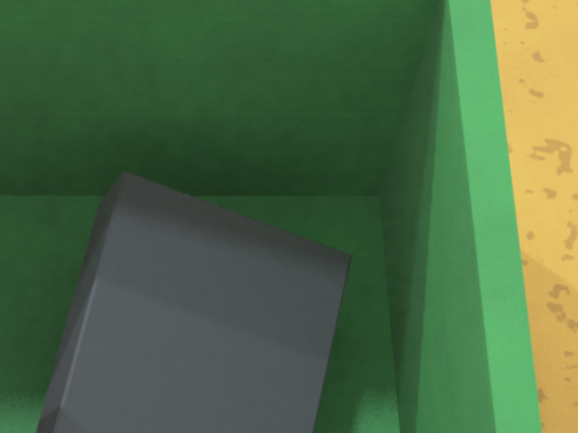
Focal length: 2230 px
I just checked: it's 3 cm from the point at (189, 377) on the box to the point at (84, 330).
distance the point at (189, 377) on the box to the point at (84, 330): 3 cm
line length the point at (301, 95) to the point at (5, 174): 9 cm
